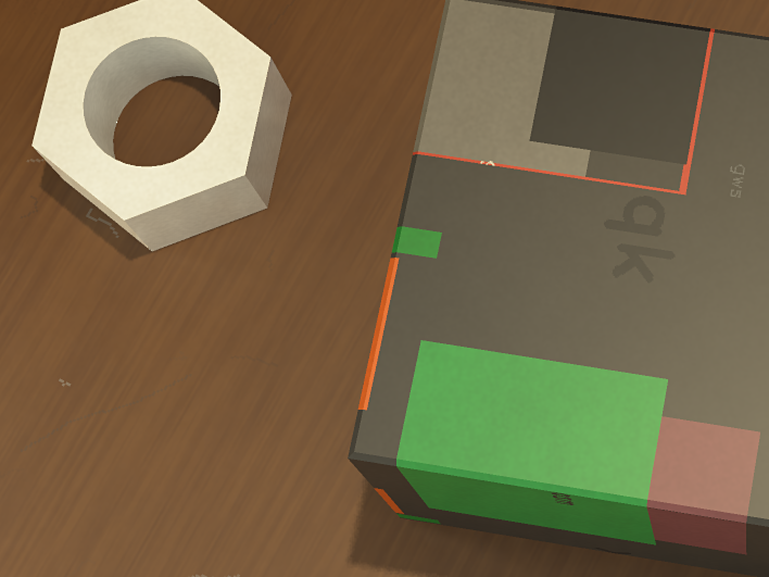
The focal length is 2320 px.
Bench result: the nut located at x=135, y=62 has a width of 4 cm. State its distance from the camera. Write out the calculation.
Physical span = 4.0 cm, as given
Opposite edges: (60, 31), (269, 201)
Span in pixels = √((269 − 60)² + (201 − 31)²) = 269 px
Distance from the camera = focal length × physical span ÷ span in pixels = 2320 × 4.0 ÷ 269 = 34.5 cm
